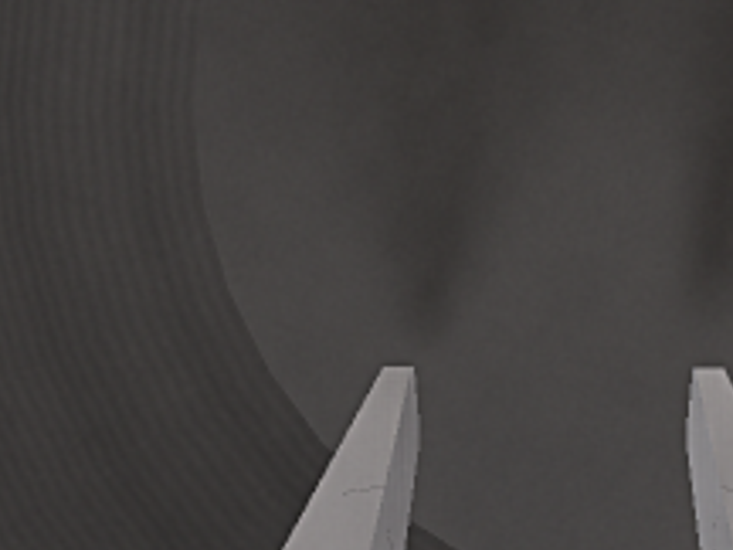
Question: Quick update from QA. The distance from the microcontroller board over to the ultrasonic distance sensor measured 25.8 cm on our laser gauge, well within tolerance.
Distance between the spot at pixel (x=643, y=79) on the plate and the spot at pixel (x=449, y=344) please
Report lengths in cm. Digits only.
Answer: 4.4

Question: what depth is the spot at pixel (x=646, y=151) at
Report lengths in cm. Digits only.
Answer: 13.2

